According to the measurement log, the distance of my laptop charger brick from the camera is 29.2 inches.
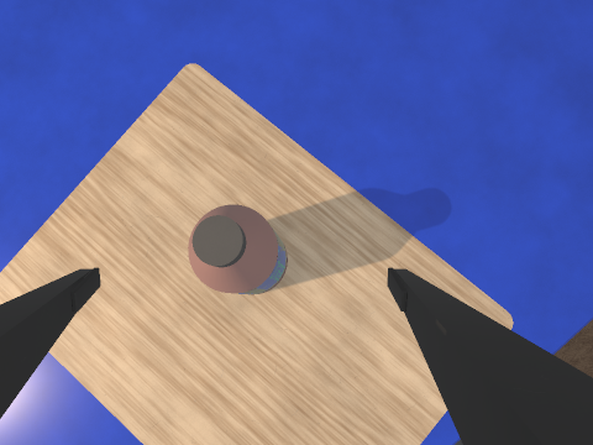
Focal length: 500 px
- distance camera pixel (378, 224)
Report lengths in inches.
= 17.3
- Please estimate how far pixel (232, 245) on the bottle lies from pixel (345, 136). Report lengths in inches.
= 7.9
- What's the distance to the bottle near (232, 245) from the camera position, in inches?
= 11.6
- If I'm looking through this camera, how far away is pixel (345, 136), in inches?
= 17.9
